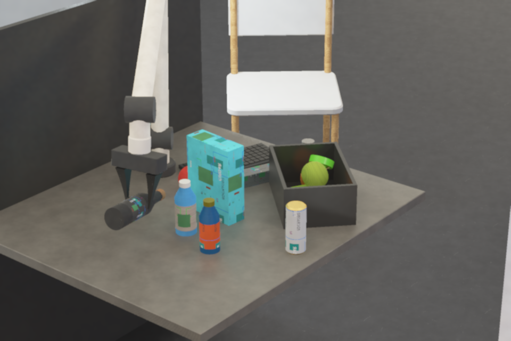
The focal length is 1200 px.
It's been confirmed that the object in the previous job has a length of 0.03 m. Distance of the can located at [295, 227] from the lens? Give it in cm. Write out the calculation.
Actual size ≈ 14.1 cm
Edges: (295, 254), (296, 201)
Size in pixels = √((296 - 295)² + (254 - 201)²) = 53 px
Depth = focal length · actual size / size in pixels = 1200 · 14.1 / 53 = 319.2 cm
